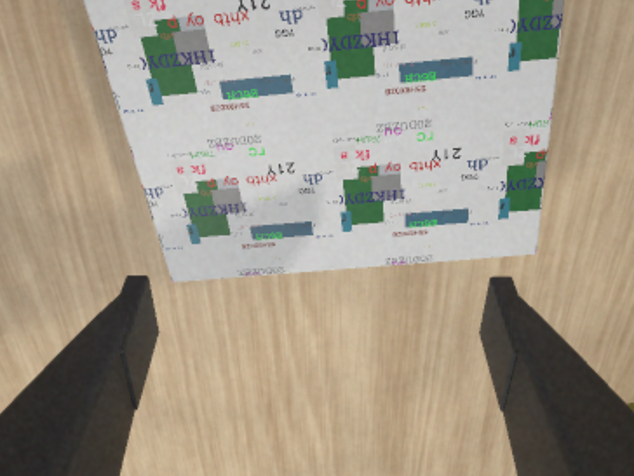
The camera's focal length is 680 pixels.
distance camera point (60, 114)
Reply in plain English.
About 27 cm.

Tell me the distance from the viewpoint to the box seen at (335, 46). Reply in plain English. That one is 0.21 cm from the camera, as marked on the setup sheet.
It looks closer to 21 cm, so I'd double-check that 0.21 cm.

